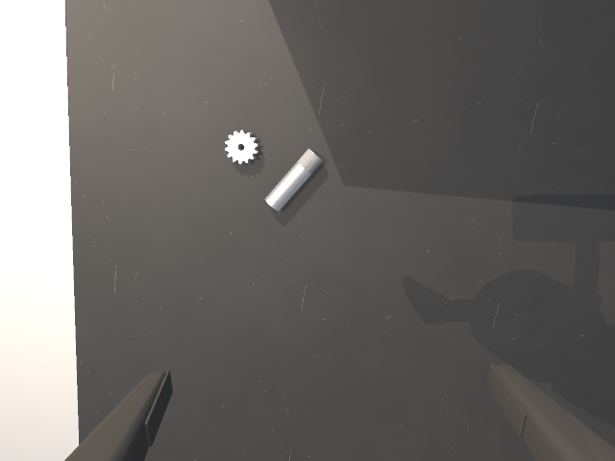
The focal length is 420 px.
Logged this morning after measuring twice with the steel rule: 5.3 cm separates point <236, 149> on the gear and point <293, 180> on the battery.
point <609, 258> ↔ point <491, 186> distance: 12.2 cm
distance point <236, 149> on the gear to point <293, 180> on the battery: 5.3 cm
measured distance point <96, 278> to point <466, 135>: 34.8 cm
